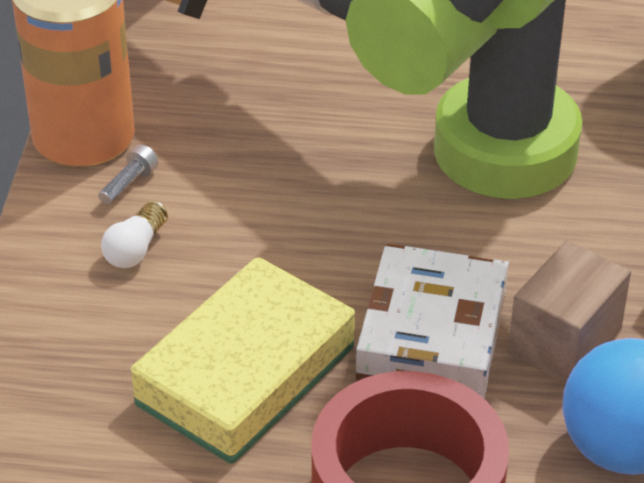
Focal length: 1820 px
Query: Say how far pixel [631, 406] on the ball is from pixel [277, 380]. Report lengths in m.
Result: 0.19 meters
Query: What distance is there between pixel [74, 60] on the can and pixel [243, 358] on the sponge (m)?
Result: 0.22 meters
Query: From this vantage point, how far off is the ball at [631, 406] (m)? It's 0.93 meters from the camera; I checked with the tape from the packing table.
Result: 0.93 meters
